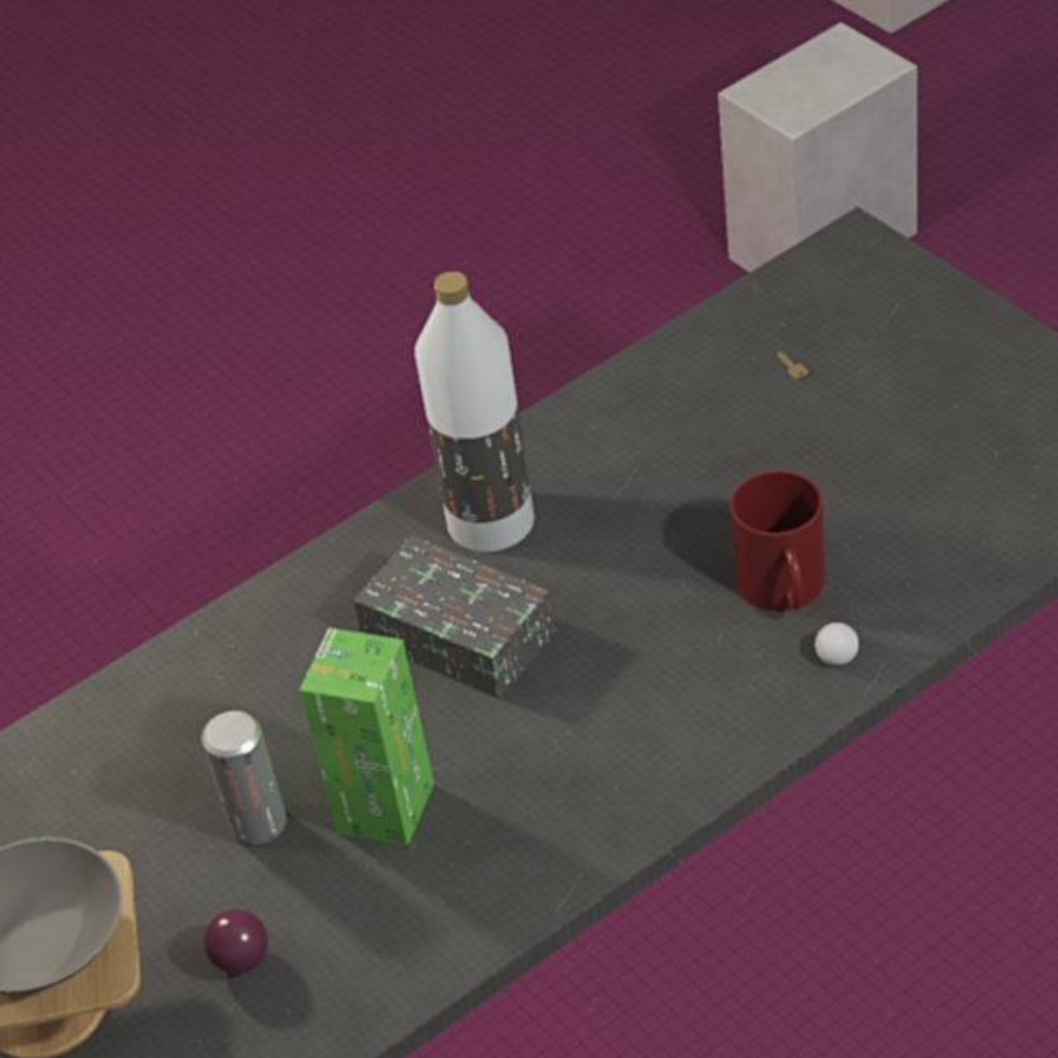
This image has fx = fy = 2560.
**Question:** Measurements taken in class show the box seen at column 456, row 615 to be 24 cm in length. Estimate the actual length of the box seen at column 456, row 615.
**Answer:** 24 cm

